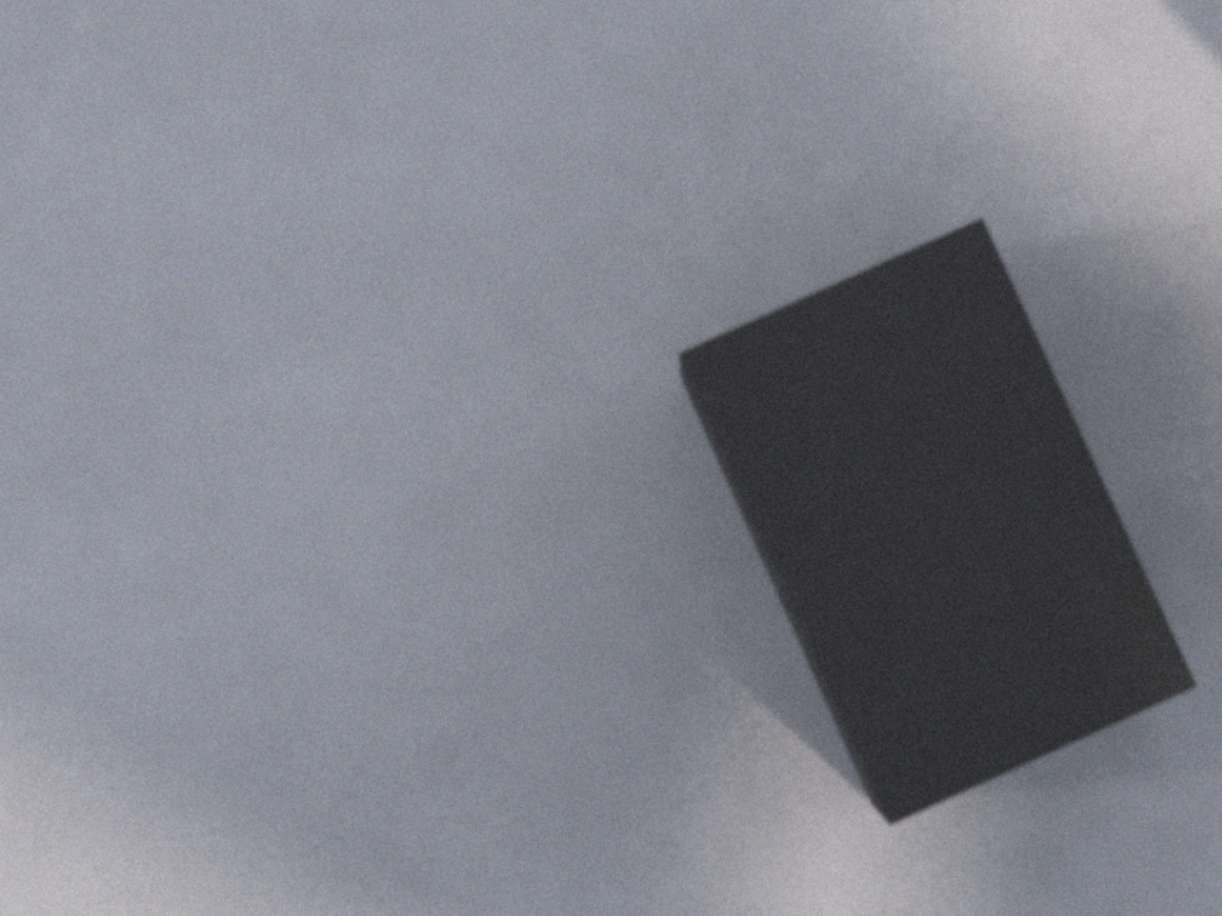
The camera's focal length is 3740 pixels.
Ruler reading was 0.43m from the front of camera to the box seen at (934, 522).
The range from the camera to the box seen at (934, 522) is 0.43m.
